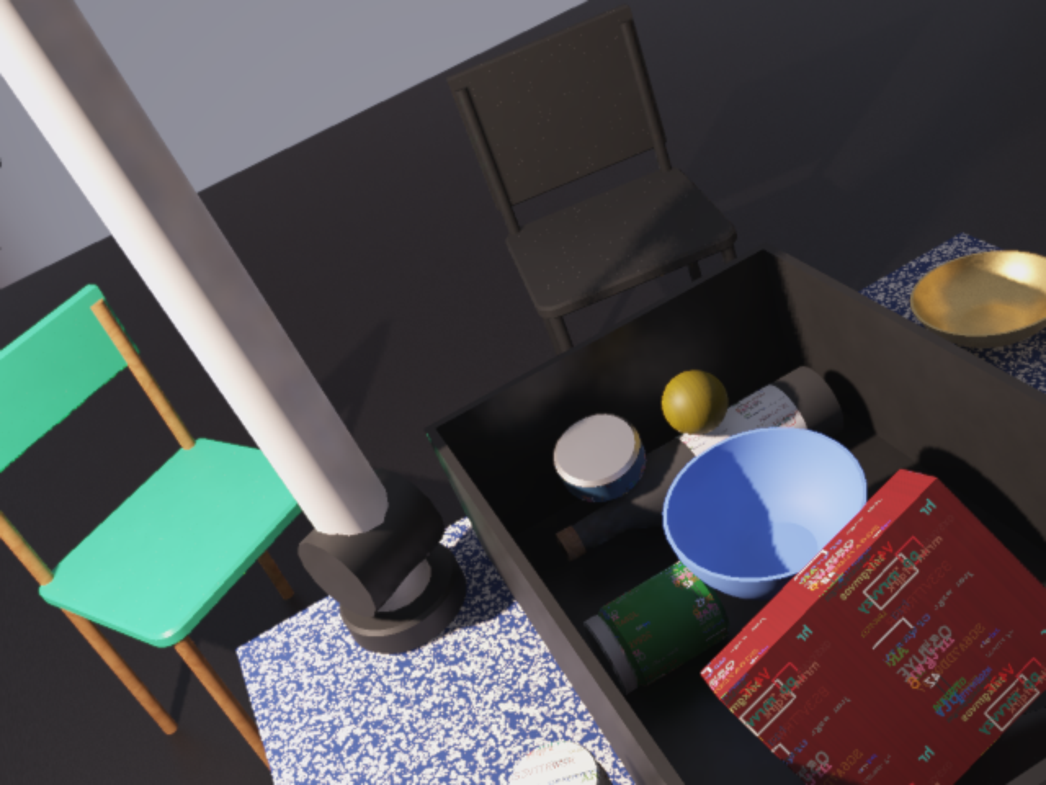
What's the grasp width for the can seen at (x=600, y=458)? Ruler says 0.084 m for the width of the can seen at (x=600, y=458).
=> The true width of the can seen at (x=600, y=458) is 0.084 m.
